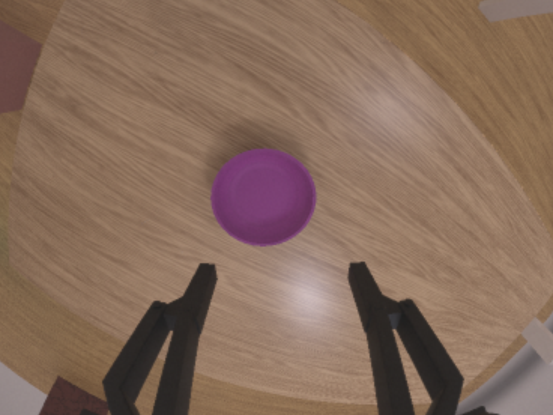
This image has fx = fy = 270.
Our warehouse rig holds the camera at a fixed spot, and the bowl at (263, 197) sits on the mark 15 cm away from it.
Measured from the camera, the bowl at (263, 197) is 15 cm away.
